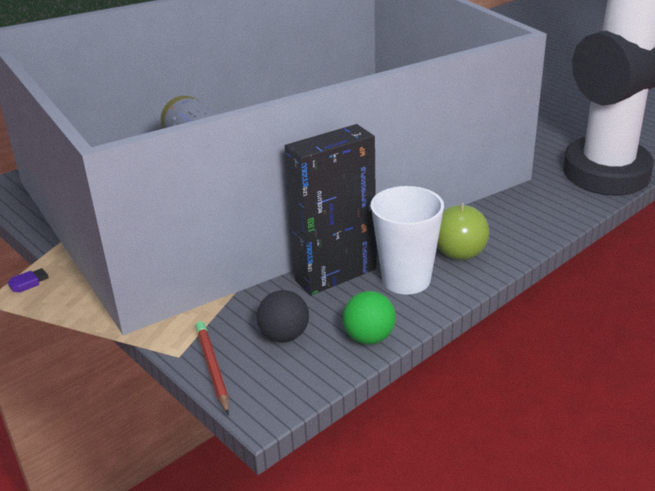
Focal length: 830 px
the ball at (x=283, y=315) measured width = 5.3 cm
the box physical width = 9.2 cm
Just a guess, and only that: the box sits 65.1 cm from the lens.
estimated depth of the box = 92.3 cm
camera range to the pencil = 84.8 cm
